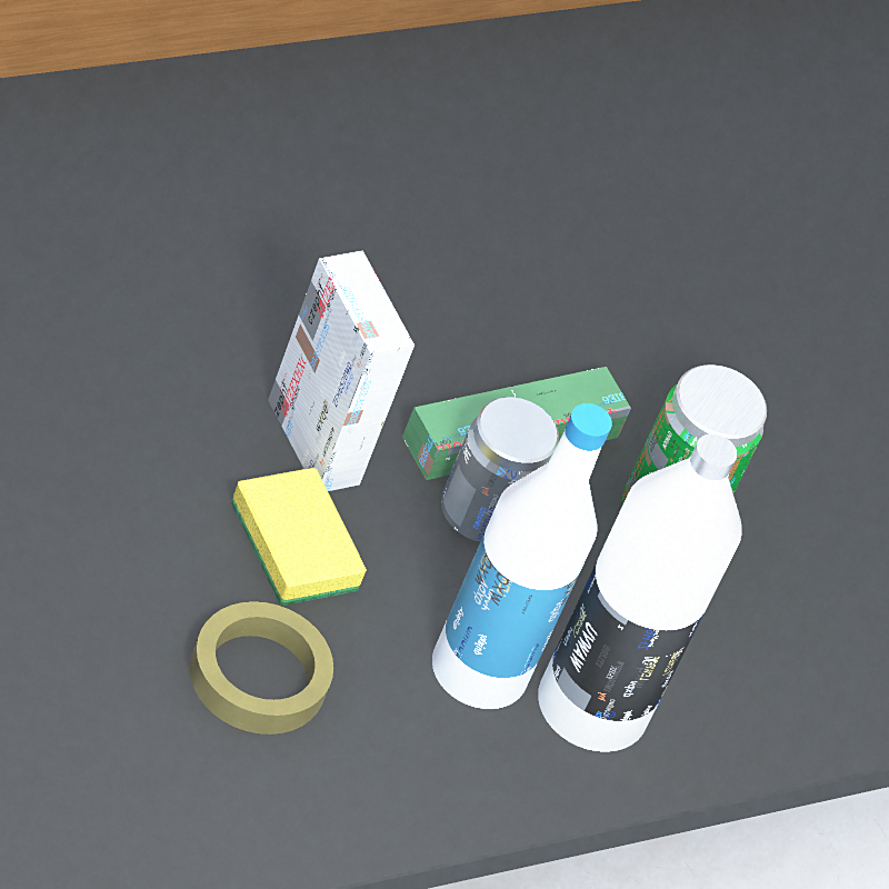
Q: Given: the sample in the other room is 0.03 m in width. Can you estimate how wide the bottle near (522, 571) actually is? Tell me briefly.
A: 0.08 m
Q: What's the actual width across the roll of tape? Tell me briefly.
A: Roughly 0.1 m.
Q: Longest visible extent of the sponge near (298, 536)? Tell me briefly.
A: Somewhere around 0.11 m.
